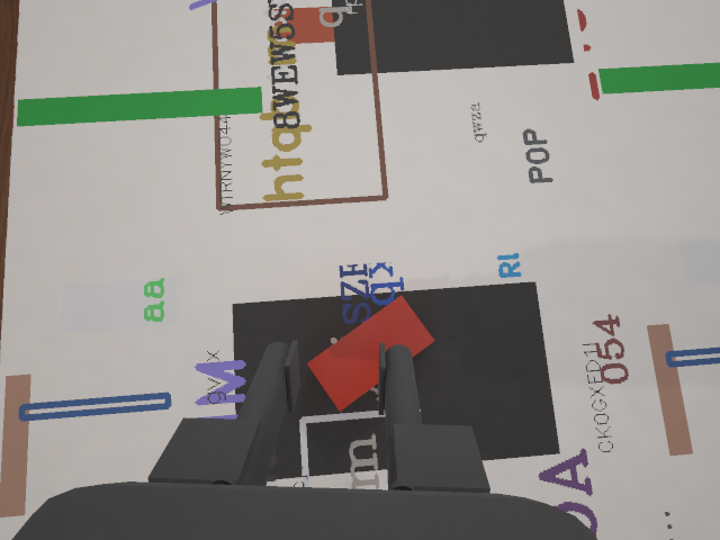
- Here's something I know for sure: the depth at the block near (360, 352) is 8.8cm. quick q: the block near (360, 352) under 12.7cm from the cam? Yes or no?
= yes
